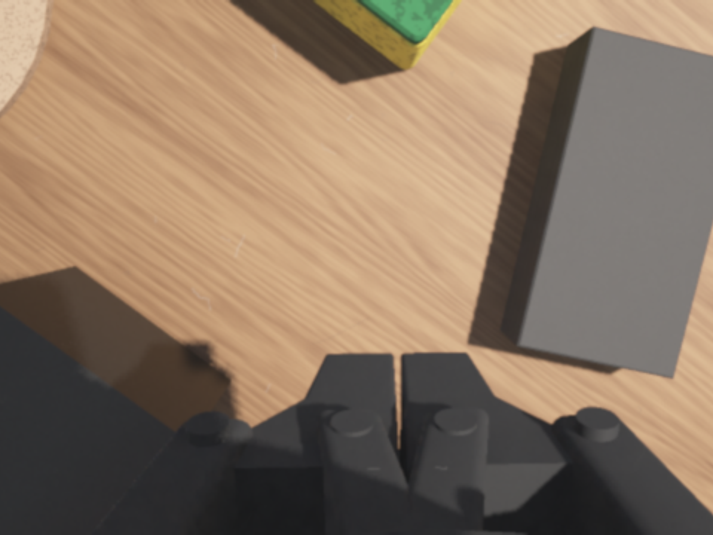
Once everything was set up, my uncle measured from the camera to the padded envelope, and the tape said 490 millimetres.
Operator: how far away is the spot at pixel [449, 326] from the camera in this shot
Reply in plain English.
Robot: I'd estimate 216 millimetres.
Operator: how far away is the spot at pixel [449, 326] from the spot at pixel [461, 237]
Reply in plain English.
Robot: They're about 27 millimetres apart.
